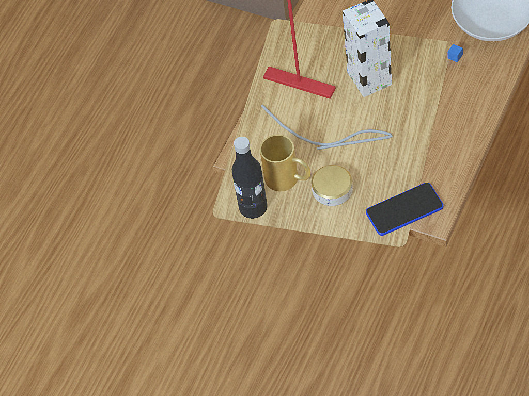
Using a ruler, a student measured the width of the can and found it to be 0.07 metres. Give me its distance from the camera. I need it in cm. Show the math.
Physical size ≈ 7.0 cm, as given
Opposite edges: (311, 185), (352, 185)
Size in the image = 352 - 311 = 41 px
Focal length ≈ 1570 px
Distance = focal length * physical size / size in the image = 1570 * 7.0 / 41 = 268.0 cm
